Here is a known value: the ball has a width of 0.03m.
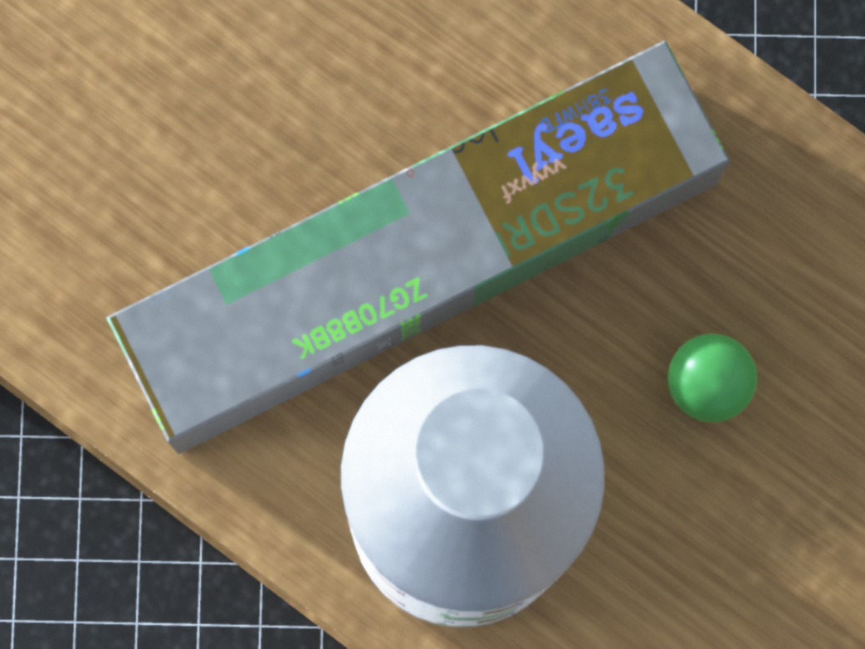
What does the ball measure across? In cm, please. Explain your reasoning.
Physical size ≈ 3.0 cm (as stated)
No estimate is needed, so the answer is 3.0 cm.
